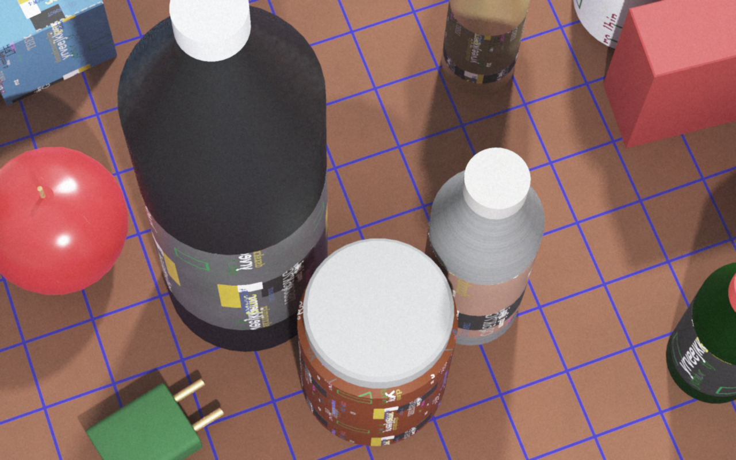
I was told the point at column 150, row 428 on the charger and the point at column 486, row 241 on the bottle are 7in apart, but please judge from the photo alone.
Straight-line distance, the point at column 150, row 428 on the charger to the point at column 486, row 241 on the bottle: 8in.
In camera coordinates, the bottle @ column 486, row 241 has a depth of 32in.
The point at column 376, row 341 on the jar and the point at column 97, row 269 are 7in apart.
